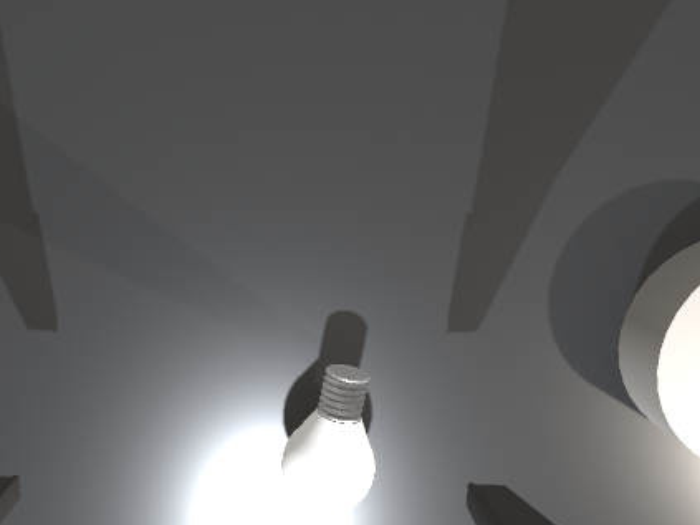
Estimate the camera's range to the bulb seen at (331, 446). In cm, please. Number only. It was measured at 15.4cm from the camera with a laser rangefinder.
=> 15.4
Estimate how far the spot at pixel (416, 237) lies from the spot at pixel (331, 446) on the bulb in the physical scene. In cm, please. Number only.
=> 5.7
